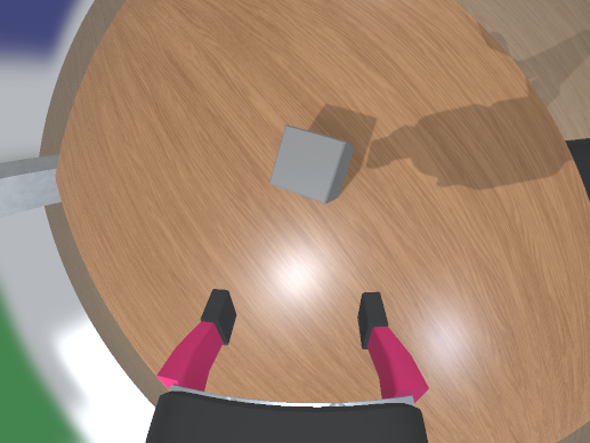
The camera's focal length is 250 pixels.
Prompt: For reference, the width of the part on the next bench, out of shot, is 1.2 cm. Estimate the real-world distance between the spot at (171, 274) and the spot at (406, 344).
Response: 35.4 cm.

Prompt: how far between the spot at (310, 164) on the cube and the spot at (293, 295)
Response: 15.9 cm.

